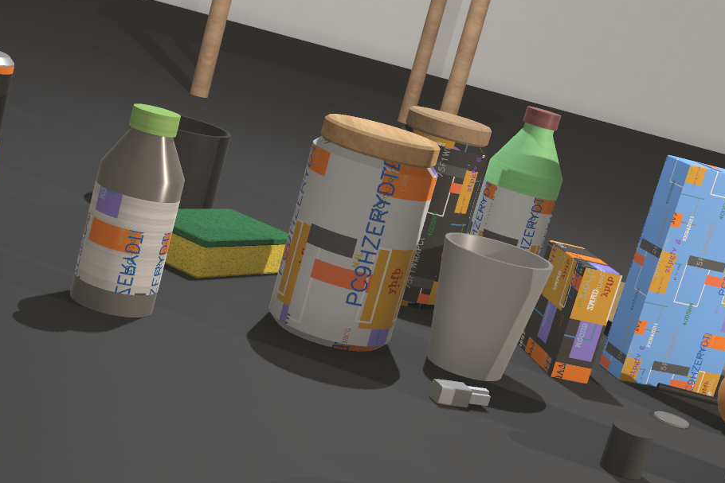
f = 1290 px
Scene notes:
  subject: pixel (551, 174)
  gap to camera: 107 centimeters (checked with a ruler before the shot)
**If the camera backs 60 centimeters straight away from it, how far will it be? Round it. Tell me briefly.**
It works out to 167 centimeters.

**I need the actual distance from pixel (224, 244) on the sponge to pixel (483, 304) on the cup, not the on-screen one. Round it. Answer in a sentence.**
A straight line from pixel (224, 244) on the sponge to pixel (483, 304) on the cup would be 20 centimeters long.

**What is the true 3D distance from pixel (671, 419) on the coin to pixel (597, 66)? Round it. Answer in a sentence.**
The direct distance between pixel (671, 419) on the coin and pixel (597, 66) works out to 312 centimeters.

